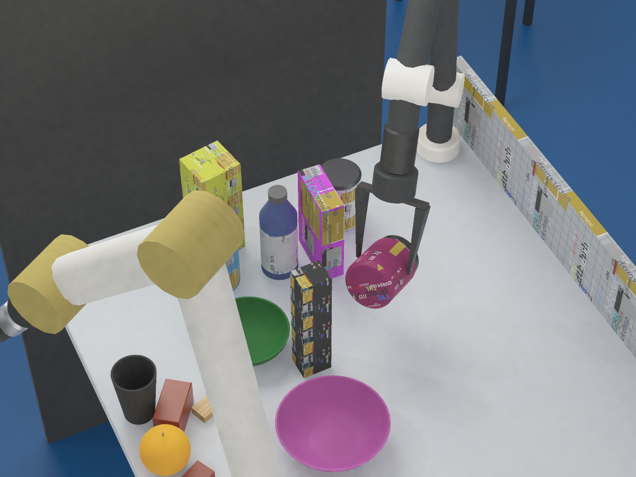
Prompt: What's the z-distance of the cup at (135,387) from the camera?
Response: 2.26 metres.

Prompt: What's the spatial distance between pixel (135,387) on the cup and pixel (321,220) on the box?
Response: 0.39 metres.

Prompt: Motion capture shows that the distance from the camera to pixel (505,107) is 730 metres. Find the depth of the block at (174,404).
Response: 2.22 metres.

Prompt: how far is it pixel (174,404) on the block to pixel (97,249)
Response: 0.59 metres.

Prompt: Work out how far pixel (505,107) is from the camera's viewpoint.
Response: I think there's been a mix-up: it looks like 4.05 metres, not 730 metres.

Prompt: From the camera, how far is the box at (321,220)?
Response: 2.34 metres.

